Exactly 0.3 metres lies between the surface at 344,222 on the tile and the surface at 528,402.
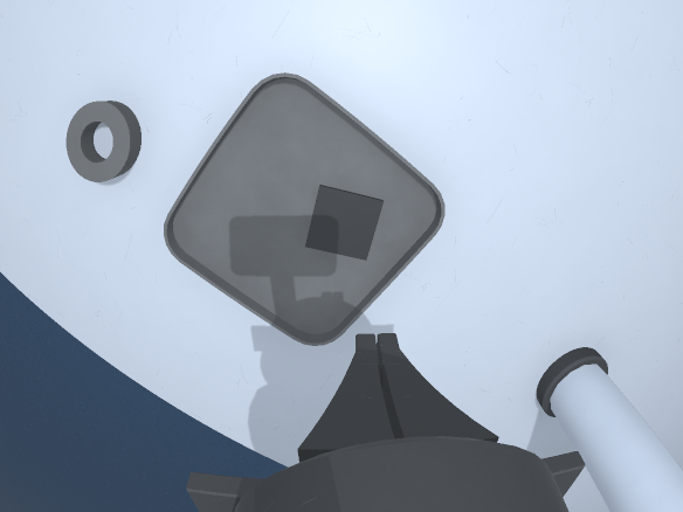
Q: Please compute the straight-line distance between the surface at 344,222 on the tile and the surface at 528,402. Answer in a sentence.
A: I get 0.3 metres.
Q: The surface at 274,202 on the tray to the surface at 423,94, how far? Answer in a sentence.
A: I get 0.137 metres.
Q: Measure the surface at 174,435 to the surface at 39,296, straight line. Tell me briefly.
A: Straight line: 1.239 metres.
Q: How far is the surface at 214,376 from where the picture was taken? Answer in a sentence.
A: It's 0.341 metres away.
